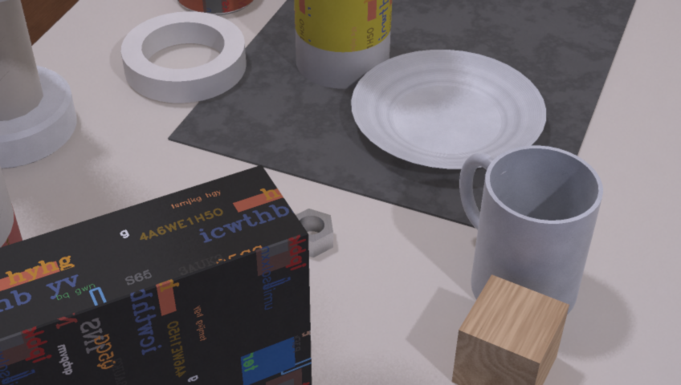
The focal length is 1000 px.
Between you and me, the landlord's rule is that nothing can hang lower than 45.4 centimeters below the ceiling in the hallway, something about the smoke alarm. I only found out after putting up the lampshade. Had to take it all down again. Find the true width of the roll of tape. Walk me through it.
Depth ≈ 90.4 cm
Edges: (123, 62), (245, 52)
Size in the image = √((245 - 123)² + (62 - 52)²) = 122 px
Physical size = depth × size in the image / focal length = 90.4 × 122 / 1000 = 11.0 cm
